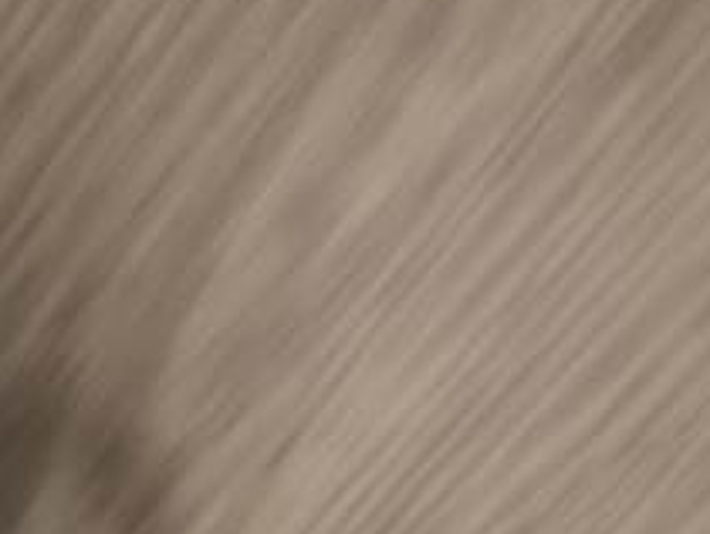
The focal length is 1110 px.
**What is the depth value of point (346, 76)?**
approx. 155mm

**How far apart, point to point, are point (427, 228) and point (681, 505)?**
approx. 62mm

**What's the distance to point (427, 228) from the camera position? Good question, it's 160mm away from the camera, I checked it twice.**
160mm

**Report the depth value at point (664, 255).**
approx. 167mm

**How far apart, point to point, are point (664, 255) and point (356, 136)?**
approx. 48mm

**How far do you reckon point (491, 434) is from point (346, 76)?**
approx. 59mm

